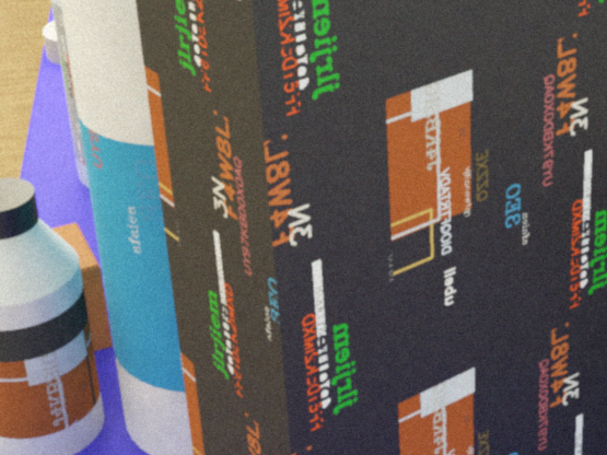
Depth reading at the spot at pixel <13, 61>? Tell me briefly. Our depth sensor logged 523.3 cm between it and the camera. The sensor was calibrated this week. 523.3 cm, as you mentioned.
